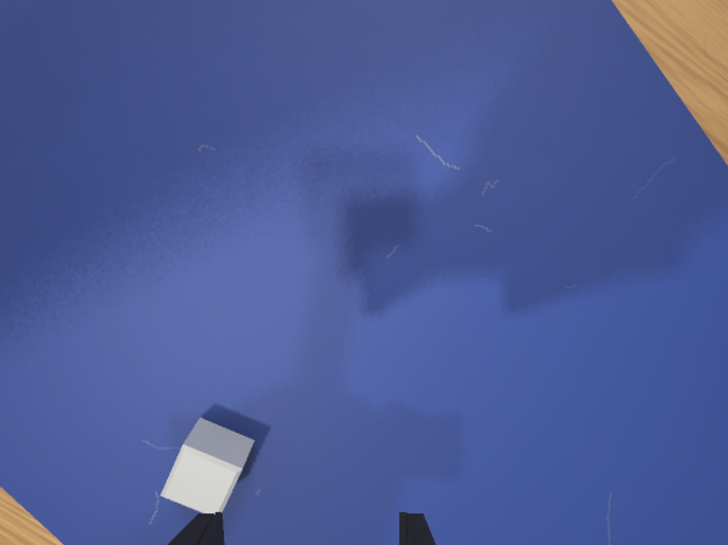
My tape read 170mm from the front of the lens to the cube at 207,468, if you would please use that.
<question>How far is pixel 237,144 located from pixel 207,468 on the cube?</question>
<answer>86mm.</answer>
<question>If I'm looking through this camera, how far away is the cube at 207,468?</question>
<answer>170mm.</answer>
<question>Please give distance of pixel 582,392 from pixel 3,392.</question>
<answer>166mm.</answer>
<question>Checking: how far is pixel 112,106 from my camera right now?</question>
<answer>164mm.</answer>
